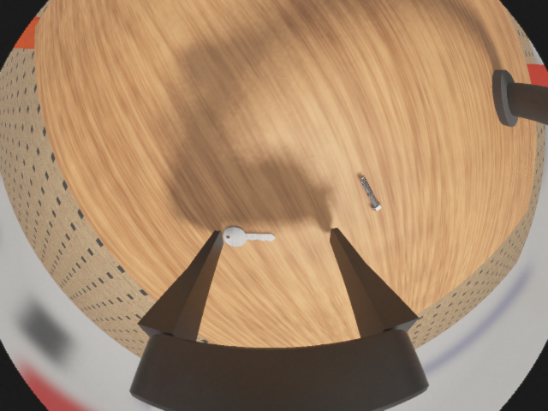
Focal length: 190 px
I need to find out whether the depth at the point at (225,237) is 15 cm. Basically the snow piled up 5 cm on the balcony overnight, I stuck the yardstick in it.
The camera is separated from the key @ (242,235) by 18 cm.
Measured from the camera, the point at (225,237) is 18 cm away.
